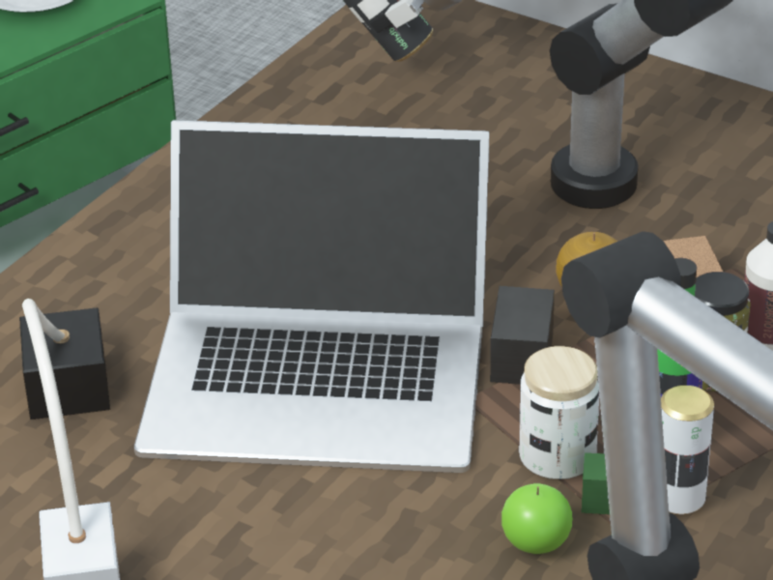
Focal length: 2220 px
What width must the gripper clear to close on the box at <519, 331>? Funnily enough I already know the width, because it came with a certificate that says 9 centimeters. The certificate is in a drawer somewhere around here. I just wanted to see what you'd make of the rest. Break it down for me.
Physical size: about 9.0 cm (your figure)
There's nothing to calculate: the width is 9.0 cm.
